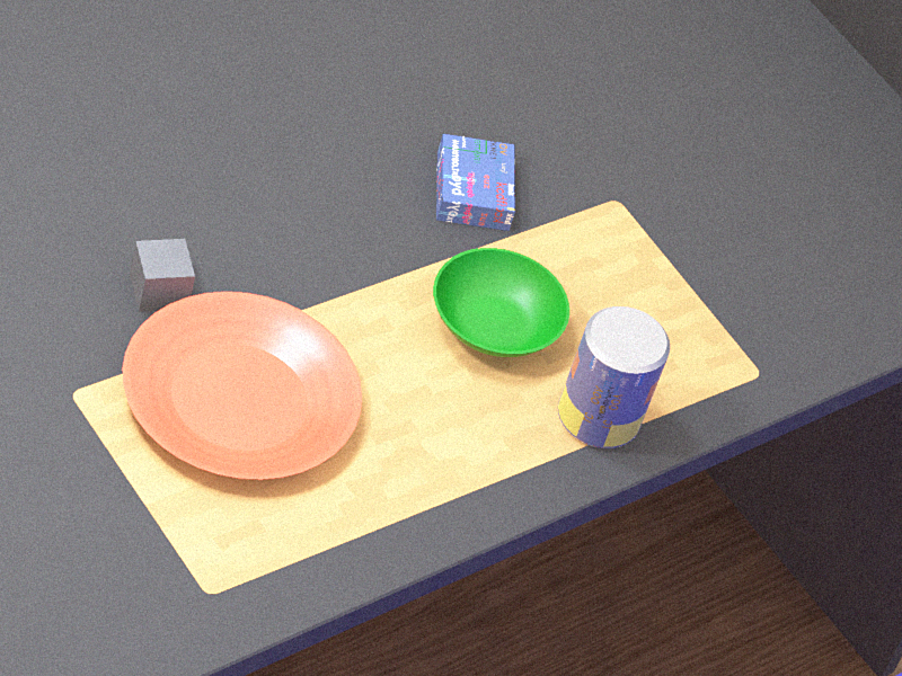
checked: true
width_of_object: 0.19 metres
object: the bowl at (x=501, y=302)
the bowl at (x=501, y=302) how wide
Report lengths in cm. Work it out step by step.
Physical size ≈ 19.0 cm, as given
There's nothing to calculate: the width is 19.0 cm.
